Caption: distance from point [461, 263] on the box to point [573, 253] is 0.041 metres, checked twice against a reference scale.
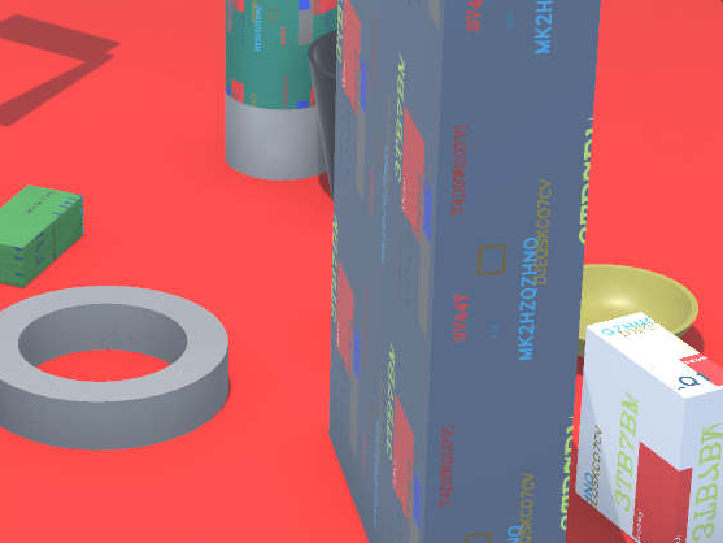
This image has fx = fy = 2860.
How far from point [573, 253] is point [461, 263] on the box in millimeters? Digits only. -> 41
